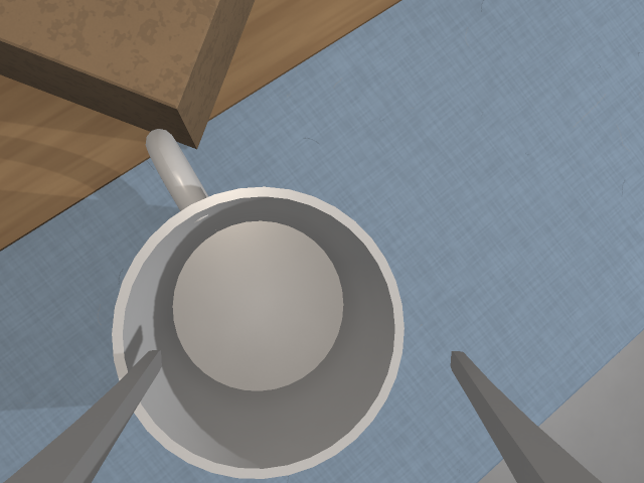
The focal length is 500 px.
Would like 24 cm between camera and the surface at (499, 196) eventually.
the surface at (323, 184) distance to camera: 25.2 cm
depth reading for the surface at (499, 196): 26.4 cm
